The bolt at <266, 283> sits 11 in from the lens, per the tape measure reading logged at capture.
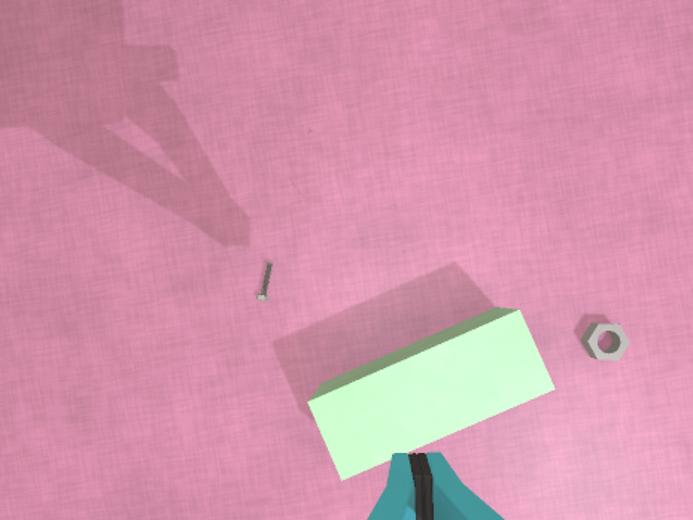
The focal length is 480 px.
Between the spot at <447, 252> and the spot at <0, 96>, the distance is 11.1 in.
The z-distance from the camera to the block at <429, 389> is 8.8 in.
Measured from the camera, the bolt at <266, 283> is 11 in away.
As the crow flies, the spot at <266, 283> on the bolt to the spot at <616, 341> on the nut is 7.8 in.
